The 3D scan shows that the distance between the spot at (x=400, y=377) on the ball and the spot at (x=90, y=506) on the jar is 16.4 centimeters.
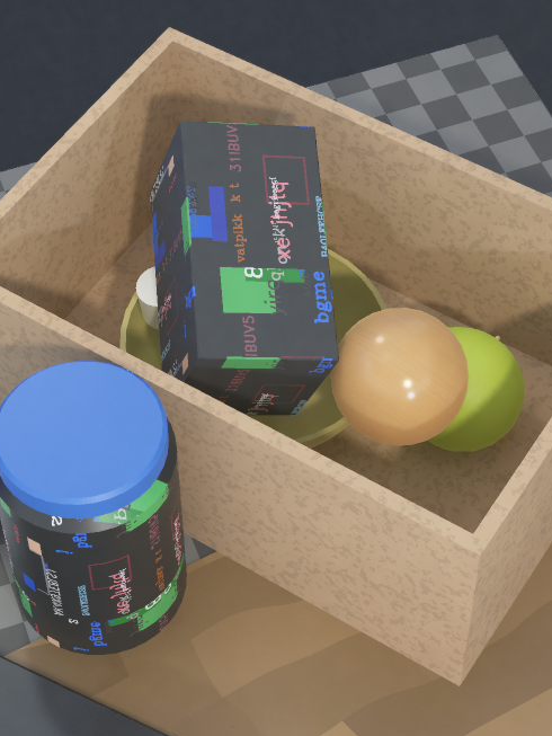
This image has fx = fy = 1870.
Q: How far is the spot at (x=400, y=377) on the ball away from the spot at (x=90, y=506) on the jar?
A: 16.4 centimeters
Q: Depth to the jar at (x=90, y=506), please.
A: Roughly 80.9 centimeters
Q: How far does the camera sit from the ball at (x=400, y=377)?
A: Roughly 87.7 centimeters
